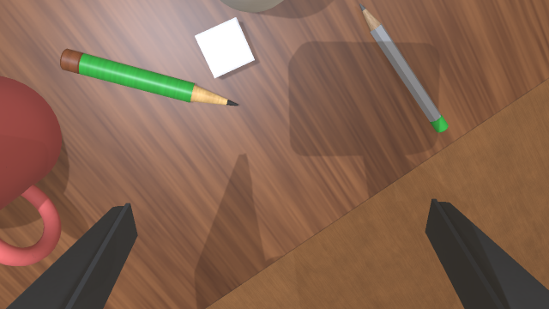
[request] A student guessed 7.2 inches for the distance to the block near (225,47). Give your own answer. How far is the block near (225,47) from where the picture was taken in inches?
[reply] 9.8 inches
